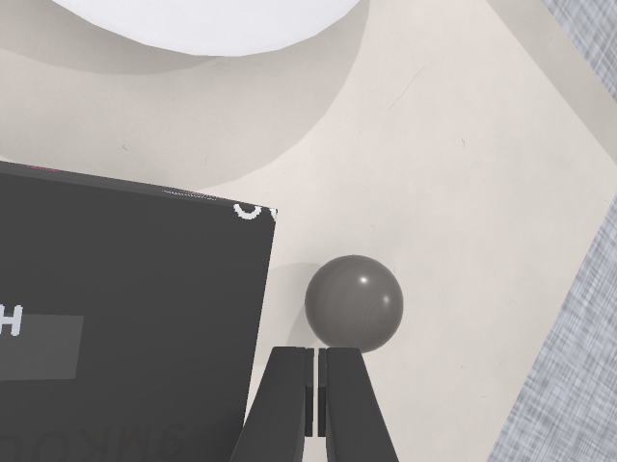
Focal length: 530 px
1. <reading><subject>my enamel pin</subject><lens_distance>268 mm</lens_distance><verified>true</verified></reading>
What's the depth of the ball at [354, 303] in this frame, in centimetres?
18.6 cm
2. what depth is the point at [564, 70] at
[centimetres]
27.4 cm
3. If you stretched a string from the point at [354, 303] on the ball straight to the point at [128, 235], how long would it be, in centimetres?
10.5 cm
